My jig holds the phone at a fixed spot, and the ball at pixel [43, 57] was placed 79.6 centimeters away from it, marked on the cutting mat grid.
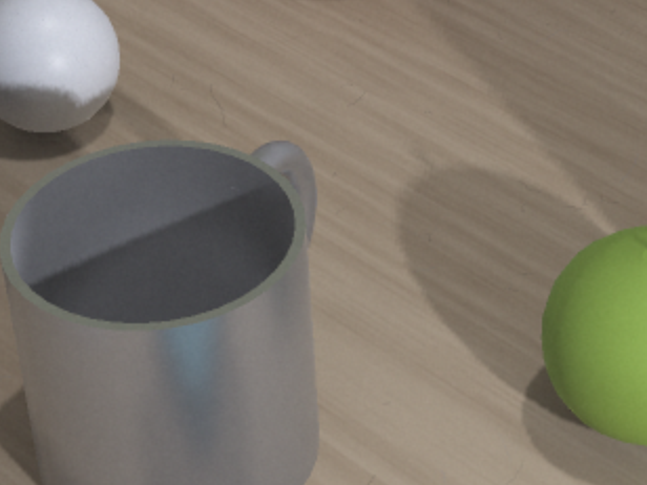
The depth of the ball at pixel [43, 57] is 79.6 centimeters.
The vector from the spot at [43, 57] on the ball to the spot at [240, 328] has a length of 22.4 centimeters.
